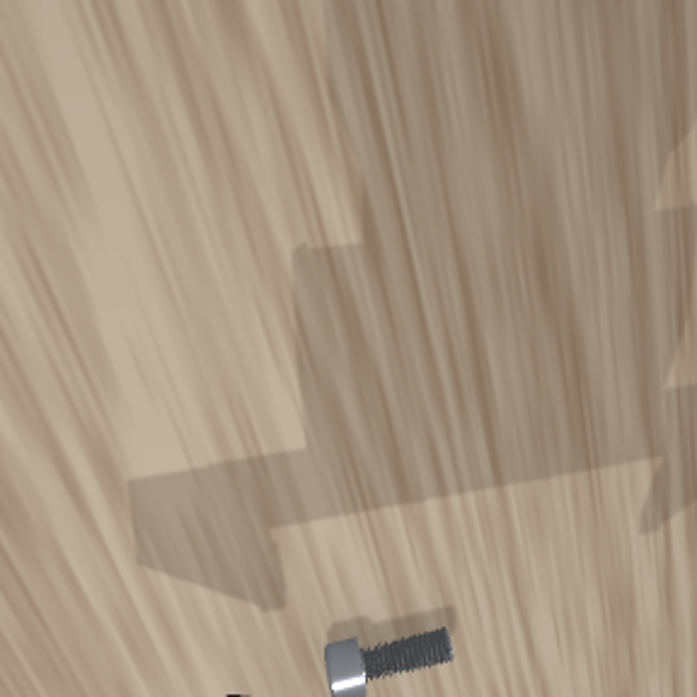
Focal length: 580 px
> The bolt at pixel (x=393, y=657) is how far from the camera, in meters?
The distance from the camera to the bolt at pixel (x=393, y=657) is 0.171m.
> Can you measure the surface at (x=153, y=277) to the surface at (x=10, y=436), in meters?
The vector from the surface at (x=153, y=277) to the surface at (x=10, y=436) has a length of 0.055m.
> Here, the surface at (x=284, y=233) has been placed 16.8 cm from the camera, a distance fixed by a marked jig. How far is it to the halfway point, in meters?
That would be 0.084m.
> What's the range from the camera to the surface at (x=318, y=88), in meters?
The distance from the camera to the surface at (x=318, y=88) is 0.165m.
